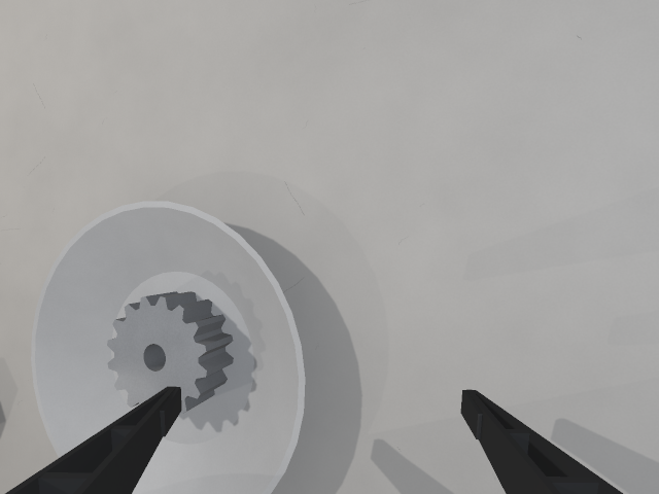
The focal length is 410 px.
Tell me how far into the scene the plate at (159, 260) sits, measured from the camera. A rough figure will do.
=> Approximately 0.22m.
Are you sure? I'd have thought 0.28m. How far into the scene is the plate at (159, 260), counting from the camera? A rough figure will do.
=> About 0.22m from the camera.
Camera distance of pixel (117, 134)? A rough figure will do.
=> The camera is 0.24m from pixel (117, 134).
